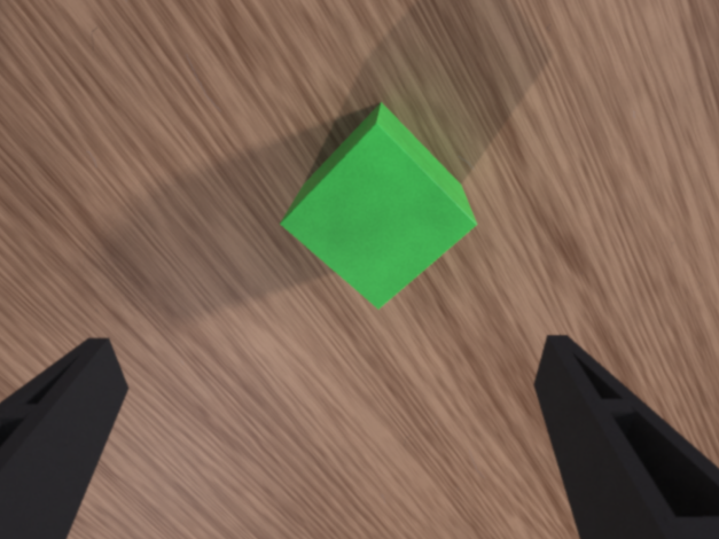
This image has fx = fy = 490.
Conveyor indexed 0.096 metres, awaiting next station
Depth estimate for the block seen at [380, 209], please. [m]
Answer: Maybe 0.164 metres.
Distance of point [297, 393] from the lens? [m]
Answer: 0.262 metres, roughly.
